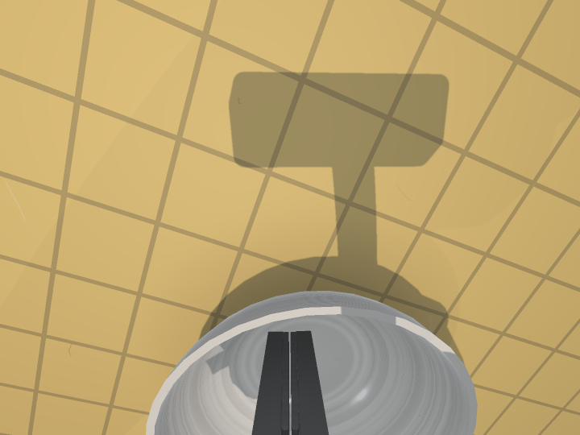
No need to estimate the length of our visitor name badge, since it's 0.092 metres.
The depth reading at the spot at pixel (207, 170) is 0.11 metres.
